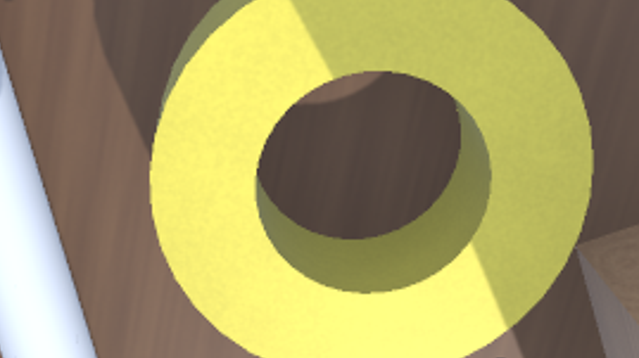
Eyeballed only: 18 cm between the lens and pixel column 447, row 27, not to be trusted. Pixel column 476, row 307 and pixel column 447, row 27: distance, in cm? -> 4.1
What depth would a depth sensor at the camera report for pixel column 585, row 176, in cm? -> 14.2
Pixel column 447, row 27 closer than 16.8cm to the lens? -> yes
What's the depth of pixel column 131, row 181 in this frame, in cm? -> 15.7
